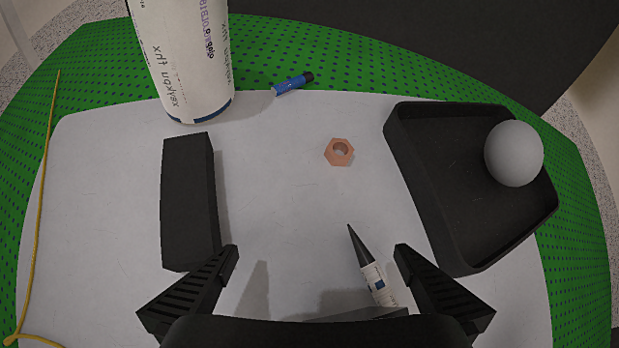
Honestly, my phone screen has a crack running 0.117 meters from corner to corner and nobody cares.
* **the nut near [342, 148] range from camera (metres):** 0.187
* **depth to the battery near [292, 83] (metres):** 0.209
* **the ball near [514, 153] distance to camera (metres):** 0.156
